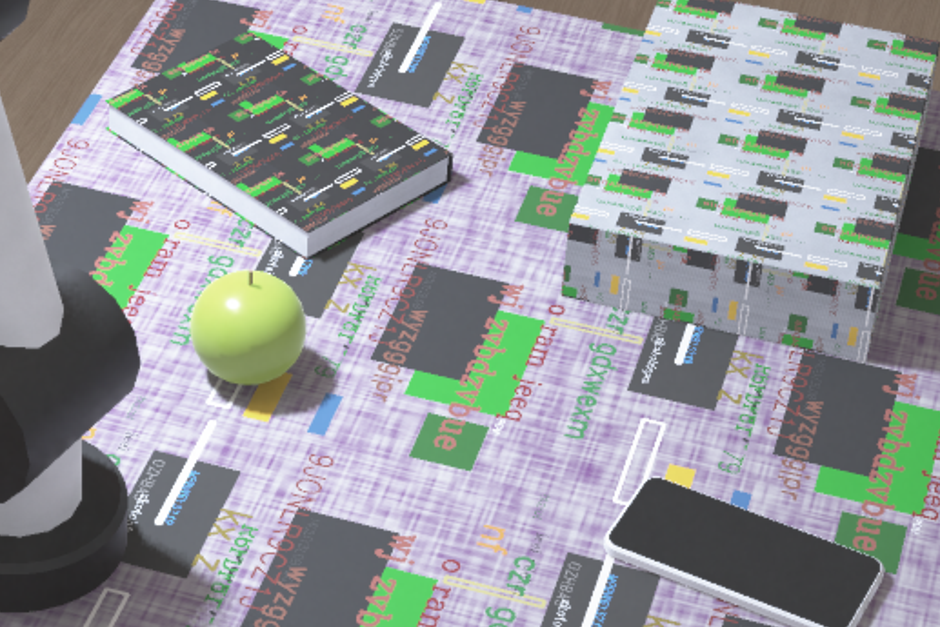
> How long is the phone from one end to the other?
14 cm.
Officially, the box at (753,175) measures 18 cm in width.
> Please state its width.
18 cm.
